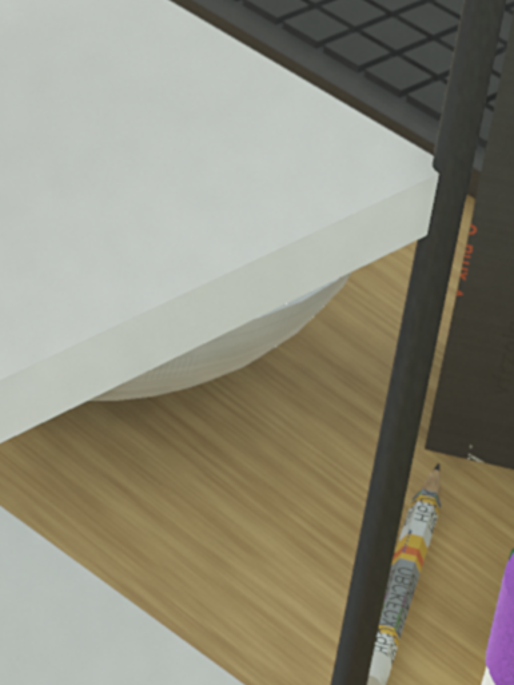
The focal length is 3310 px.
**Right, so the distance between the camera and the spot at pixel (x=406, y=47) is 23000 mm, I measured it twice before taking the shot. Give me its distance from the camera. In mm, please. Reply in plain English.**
That 23000 mm doesn't fit this picture. I'd estimate 1119 mm.

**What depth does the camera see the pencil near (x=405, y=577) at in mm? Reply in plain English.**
It's about 895 mm away.

